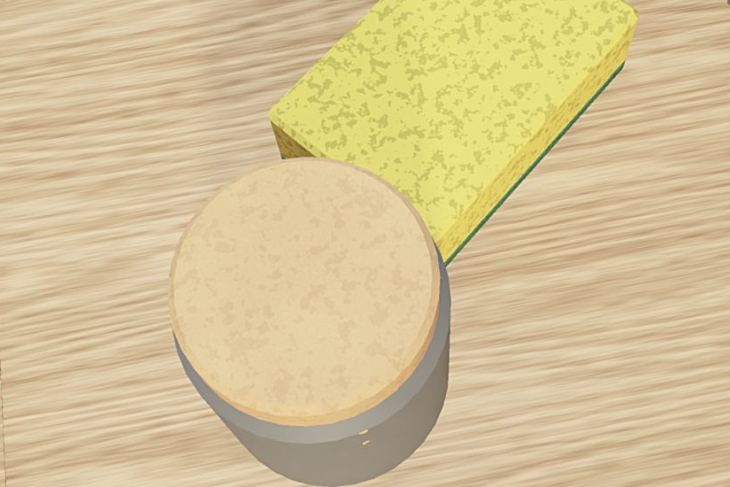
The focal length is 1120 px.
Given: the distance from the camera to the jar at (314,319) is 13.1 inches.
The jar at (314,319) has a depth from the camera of 13.1 inches.
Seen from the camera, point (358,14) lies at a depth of 19.9 inches.
